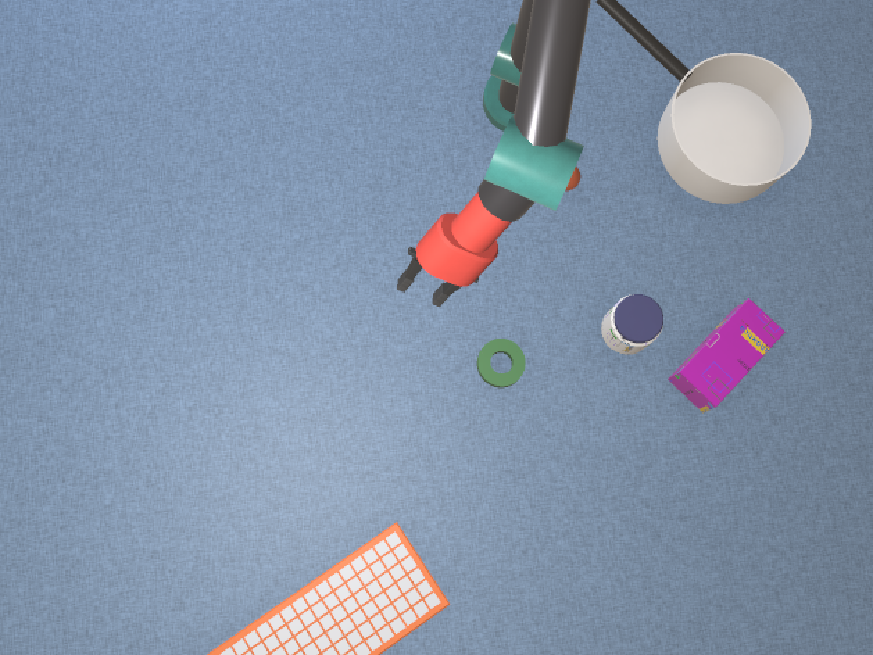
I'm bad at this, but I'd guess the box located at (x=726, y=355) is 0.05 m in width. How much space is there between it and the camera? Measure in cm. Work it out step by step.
Real span ≈ 7.2 cm
Edge pixels: (706, 337), (746, 374)
Apparent span = √((746 − 706)² + (374 − 337)²) = 54 px
Focal length ≈ 1350 px
Depth = focal length × real span ÷ apparent span = 1350 × 7.2 ÷ 54 = 180.0 cm
